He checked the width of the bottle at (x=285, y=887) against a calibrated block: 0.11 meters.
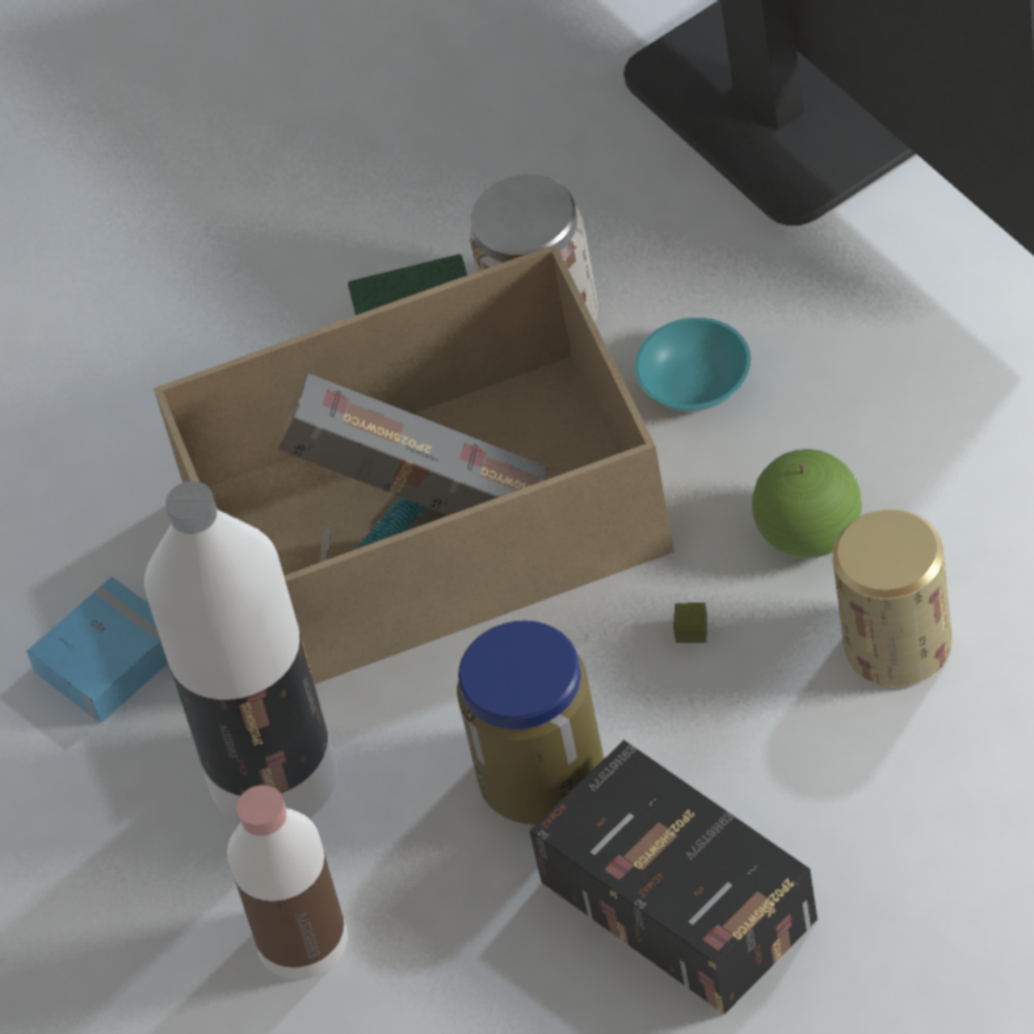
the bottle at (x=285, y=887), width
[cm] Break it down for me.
Actual size = 11.0 cm, as given
Answer: 11.0 cm
